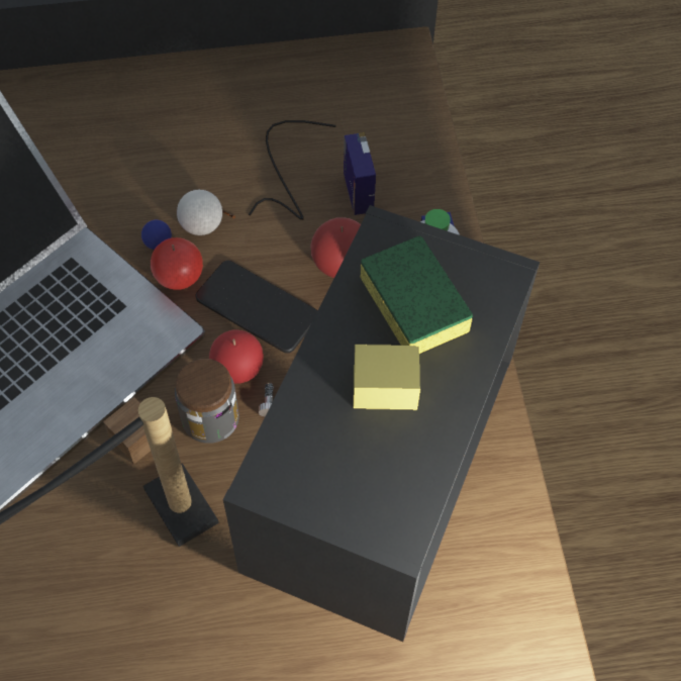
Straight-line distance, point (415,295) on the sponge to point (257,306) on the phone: 0.334 m.
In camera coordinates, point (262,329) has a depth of 1.408 m.
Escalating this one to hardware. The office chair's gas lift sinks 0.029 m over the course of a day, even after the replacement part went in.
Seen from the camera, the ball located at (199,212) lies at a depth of 1.443 m.
